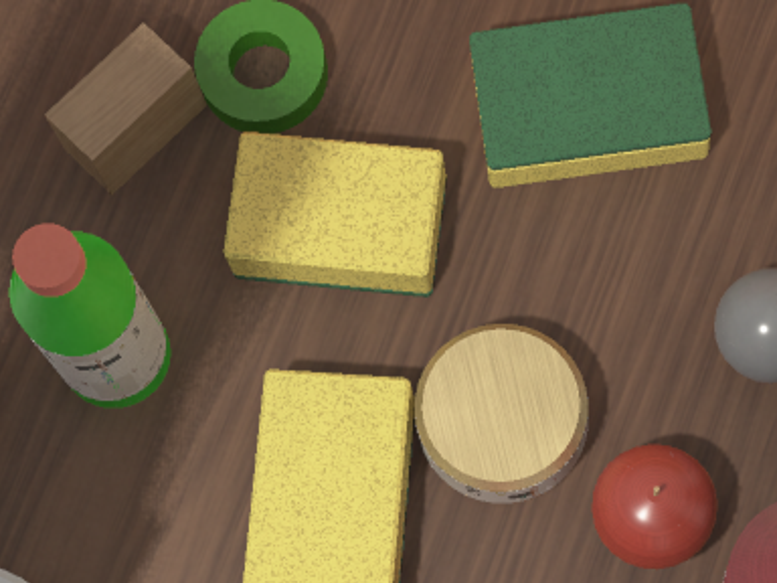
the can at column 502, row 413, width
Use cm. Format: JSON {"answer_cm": 8.4}
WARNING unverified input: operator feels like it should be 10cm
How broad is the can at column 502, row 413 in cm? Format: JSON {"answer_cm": 8.4}
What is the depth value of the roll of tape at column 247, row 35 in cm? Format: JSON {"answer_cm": 122.4}
